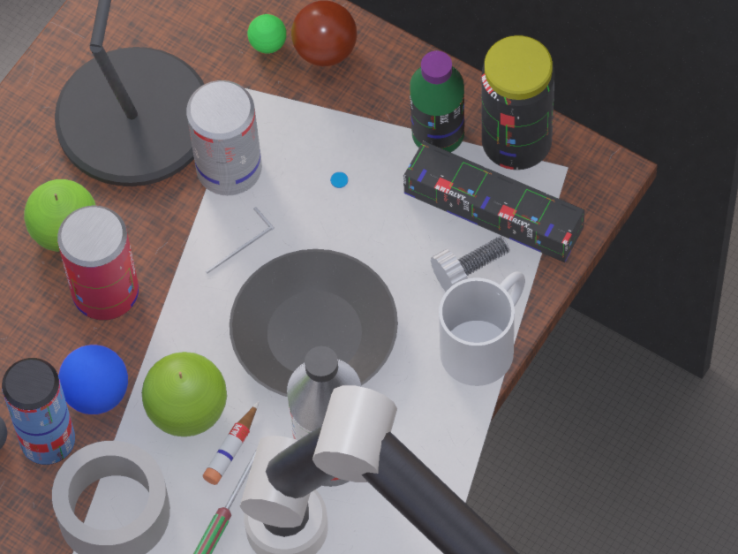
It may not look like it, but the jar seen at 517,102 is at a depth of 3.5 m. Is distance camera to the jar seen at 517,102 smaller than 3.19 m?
no
